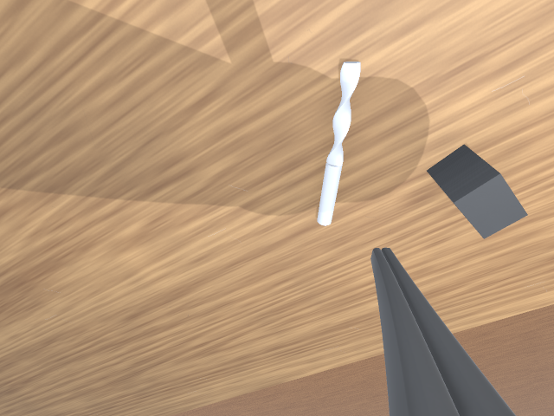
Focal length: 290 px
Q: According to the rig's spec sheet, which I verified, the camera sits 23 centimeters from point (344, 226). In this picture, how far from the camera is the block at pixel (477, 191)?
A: The camera is 17 centimeters from the block at pixel (477, 191).
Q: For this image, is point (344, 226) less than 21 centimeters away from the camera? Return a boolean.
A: False
